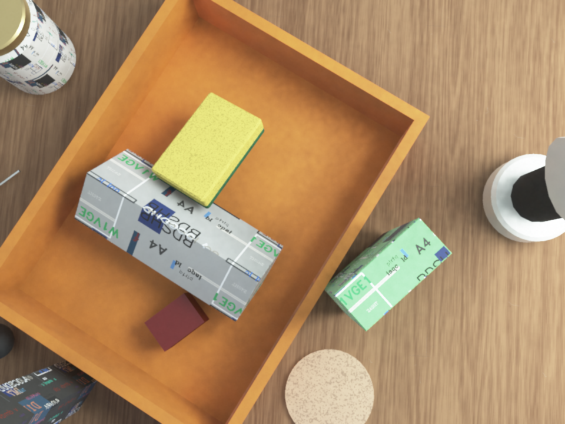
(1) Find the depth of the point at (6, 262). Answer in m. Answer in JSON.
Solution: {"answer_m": 0.574}
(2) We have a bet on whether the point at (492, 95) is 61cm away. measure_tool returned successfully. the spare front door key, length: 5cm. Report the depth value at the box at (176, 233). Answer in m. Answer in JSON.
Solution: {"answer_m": 0.549}
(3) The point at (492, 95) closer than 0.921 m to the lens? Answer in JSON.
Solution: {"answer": true}
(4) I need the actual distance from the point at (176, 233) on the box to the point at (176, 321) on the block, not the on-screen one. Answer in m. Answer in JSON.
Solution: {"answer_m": 0.106}
